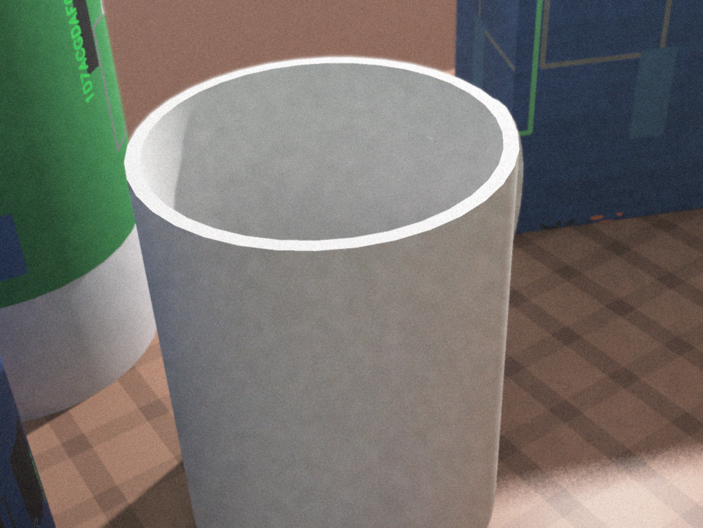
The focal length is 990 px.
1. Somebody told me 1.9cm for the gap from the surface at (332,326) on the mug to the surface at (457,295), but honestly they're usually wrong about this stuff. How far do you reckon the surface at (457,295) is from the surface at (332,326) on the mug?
Around 2.5cm.
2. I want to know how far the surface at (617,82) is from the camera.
It's about 31.7cm away.
